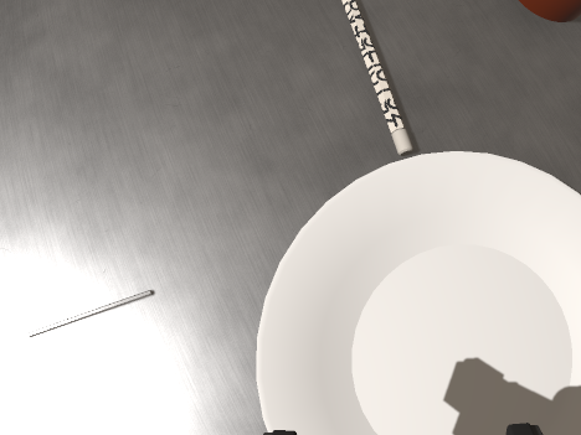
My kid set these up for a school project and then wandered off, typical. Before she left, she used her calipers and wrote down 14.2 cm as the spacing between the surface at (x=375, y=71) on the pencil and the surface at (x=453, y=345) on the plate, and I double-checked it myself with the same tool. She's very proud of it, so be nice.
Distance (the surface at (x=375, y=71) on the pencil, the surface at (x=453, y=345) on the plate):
14.2 cm
